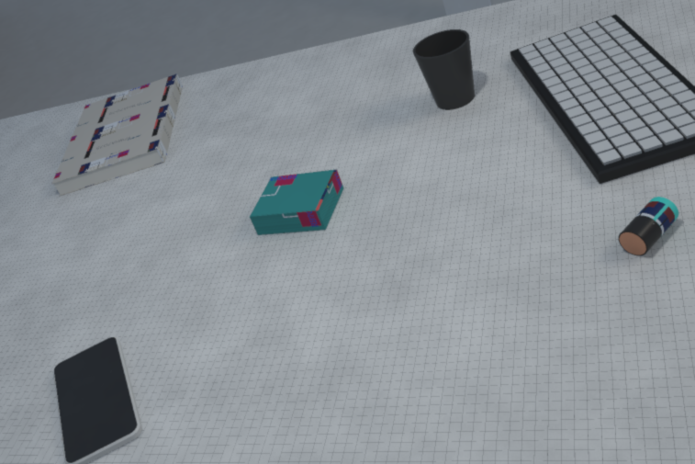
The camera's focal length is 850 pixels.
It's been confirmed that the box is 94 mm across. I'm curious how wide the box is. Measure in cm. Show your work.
True span ≈ 9.4 cm (your figure)
No estimate is needed, so the answer is 9.4 cm.
